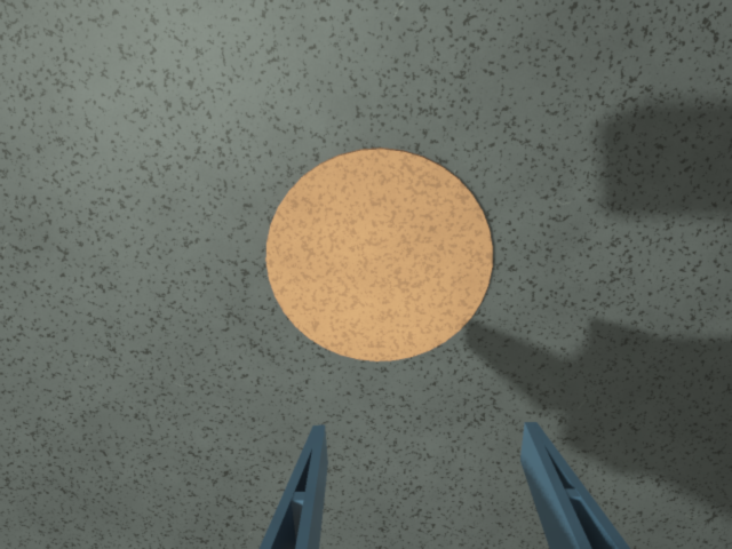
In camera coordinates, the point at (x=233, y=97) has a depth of 0.201 m.
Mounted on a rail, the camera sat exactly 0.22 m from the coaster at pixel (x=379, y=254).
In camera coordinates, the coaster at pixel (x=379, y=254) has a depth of 0.22 m.
